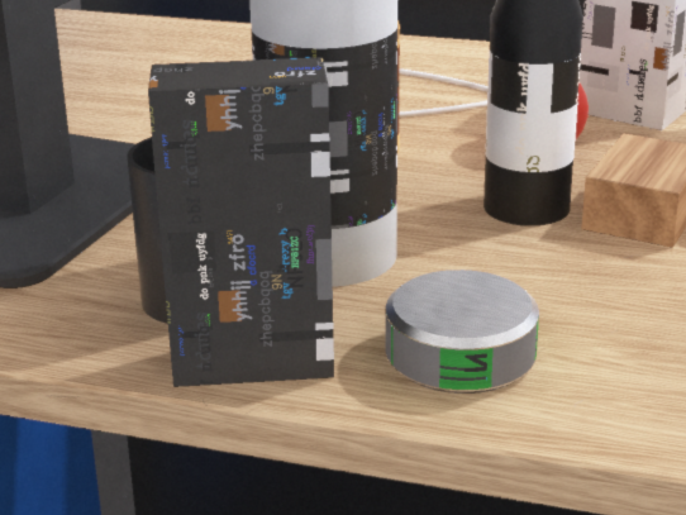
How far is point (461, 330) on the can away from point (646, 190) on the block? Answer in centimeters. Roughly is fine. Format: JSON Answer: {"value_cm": 22}
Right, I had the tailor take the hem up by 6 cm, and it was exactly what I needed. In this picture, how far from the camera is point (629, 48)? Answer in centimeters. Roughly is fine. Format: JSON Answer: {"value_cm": 103}
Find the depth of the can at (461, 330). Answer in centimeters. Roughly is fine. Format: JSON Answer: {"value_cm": 70}
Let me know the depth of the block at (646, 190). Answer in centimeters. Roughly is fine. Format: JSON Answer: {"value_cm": 85}
